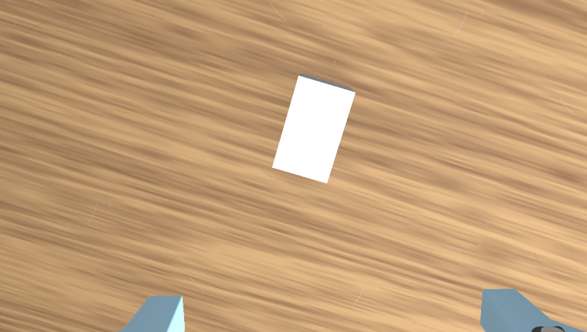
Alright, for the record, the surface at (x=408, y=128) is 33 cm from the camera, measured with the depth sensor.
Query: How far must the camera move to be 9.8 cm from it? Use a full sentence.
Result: Going by the figure you gave, it's 23.2 cm.
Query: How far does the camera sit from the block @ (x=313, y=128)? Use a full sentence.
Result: The depth of the block @ (x=313, y=128) is 28.9 cm.
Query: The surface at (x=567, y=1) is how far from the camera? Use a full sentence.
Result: Along the camera's viewing axis, the surface at (x=567, y=1) is 31.1 cm out.
